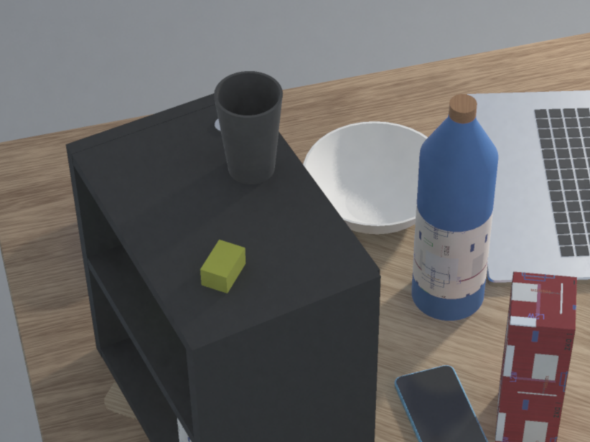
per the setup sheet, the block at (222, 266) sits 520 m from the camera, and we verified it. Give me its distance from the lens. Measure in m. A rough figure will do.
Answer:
Roughly 1.7 m. The 520 m figure must have the wrong number or unit.
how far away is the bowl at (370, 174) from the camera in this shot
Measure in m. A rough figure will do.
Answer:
2.3 m
